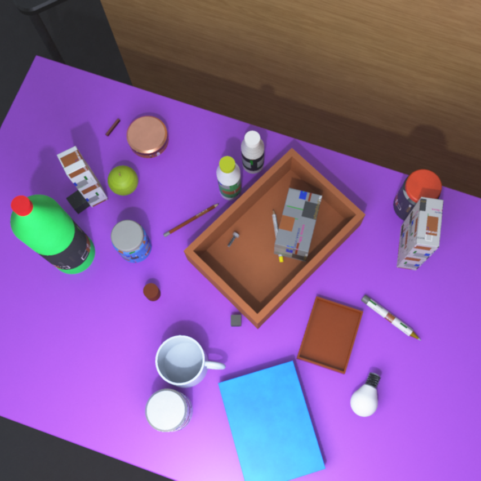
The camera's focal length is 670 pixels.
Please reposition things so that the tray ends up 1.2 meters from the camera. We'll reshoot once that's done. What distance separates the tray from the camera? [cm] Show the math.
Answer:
True size ≈ 9.8 cm
Opposite edges: (306, 327), (353, 342)
Apparent size = √((353 − 306)² + (342 − 327)²) = 49 px
Distance = focal length × true size ÷ apparent size = 670 × 9.8 ÷ 49 = 134.0 cm
